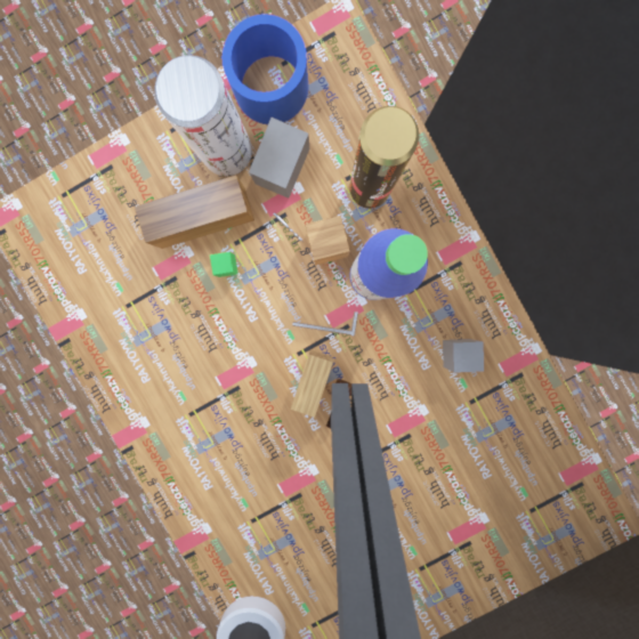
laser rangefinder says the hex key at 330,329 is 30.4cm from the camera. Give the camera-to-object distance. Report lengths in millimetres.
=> 304 millimeters, going by the figure you gave.
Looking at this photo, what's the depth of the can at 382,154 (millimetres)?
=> The camera is 206 millimeters from the can at 382,154.
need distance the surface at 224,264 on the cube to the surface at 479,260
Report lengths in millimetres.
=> I get 236 millimeters.
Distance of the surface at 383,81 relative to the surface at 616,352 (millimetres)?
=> It comes to 588 millimeters.
